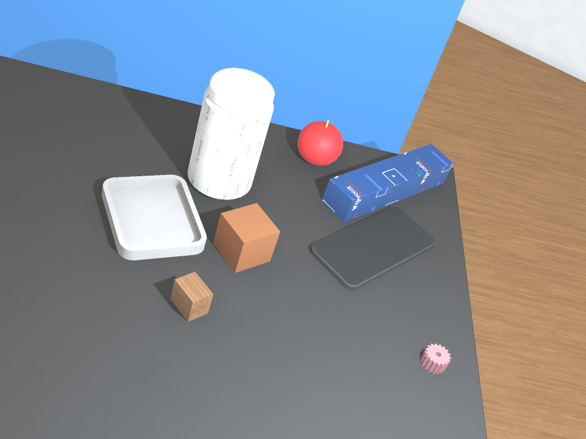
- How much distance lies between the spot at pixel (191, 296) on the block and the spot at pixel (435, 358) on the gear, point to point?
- approx. 27 centimetres
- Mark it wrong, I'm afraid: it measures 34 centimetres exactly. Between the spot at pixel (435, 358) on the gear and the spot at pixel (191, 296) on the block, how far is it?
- 34 centimetres
